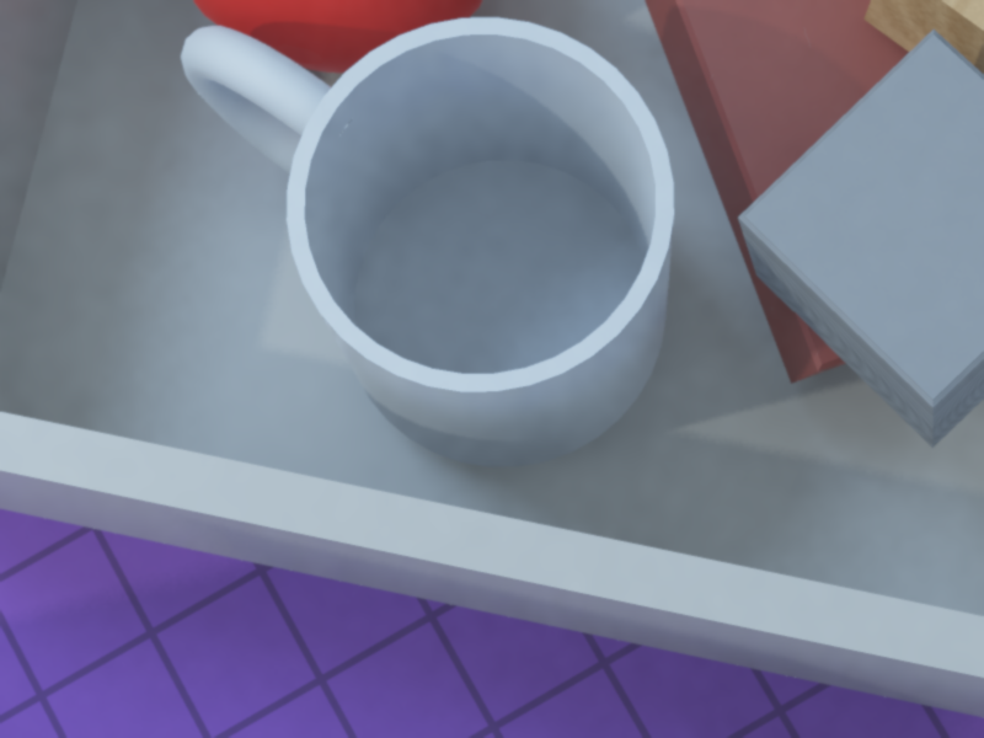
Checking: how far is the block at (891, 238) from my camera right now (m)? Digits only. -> 0.374
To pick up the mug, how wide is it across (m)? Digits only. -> 0.065
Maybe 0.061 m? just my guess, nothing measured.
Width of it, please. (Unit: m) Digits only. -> 0.065
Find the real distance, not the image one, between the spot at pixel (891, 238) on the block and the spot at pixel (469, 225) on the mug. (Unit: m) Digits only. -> 0.112
